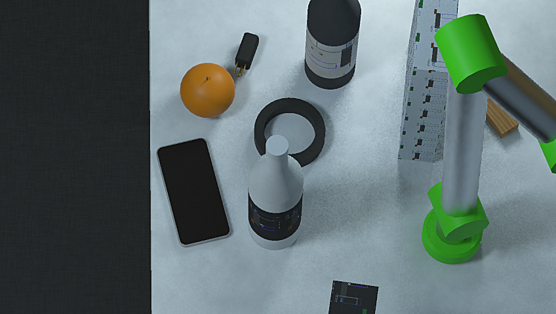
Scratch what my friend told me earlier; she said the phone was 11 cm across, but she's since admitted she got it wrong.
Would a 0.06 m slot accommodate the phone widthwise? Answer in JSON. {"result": false}
